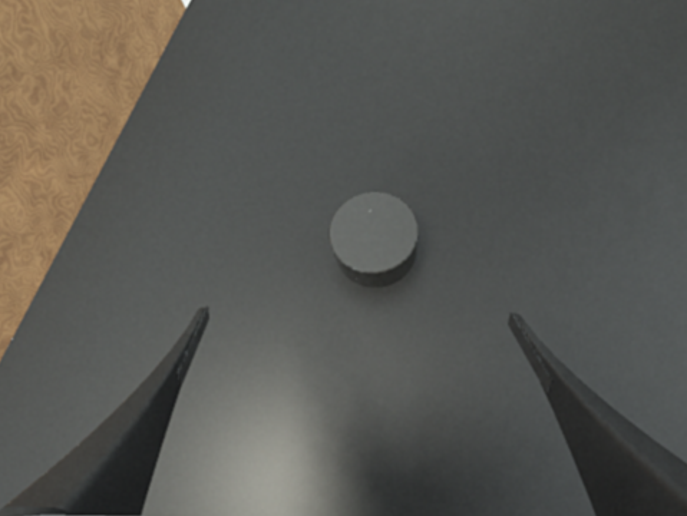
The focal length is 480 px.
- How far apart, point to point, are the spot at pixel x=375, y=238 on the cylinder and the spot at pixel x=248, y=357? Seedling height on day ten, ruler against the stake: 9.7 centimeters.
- 8.6 centimeters
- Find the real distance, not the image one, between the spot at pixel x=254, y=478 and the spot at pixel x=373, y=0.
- 29 centimeters
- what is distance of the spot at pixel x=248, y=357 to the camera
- 24 centimeters
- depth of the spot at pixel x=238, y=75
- 30.6 centimeters
